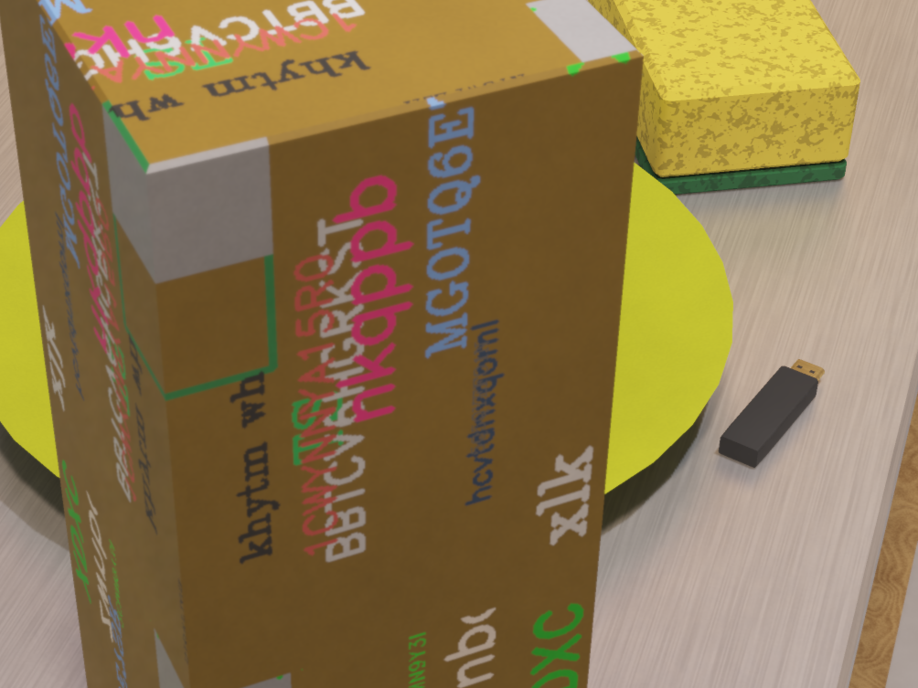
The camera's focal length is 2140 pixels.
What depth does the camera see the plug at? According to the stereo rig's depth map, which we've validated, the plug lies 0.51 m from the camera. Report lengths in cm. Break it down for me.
Depth = 51.0 cm (given)
No estimate is needed, so the answer is 51.0 cm.
